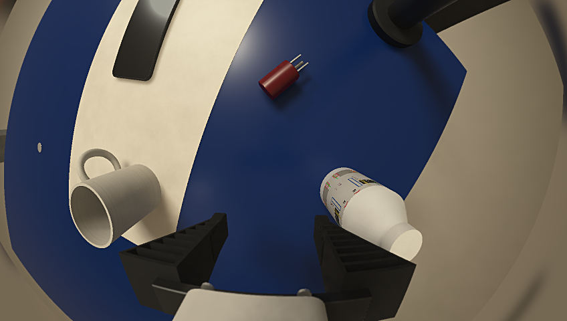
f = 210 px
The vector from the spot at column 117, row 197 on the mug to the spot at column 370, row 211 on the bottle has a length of 238 mm.
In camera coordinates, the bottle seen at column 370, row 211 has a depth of 155 mm.
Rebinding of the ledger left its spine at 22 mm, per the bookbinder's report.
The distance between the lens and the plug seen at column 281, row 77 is 213 mm.
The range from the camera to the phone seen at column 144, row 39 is 215 mm.
